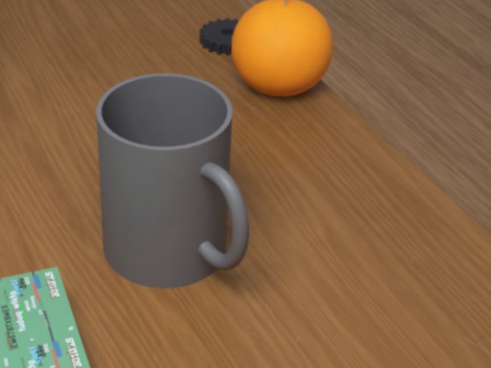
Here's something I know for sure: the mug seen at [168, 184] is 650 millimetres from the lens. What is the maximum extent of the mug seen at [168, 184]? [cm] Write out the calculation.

Distance ≈ 65.0 cm (your figure)
Edges: (167, 73), (178, 287)
Span in the image = sqrt((178 - 167)^2 + (287 - 73)^2) = 214 px
Focal length ≈ 1020 px
Physical span = distance * span in the image / focal length = 65.0 * 214 / 1020 = 13.6 cm
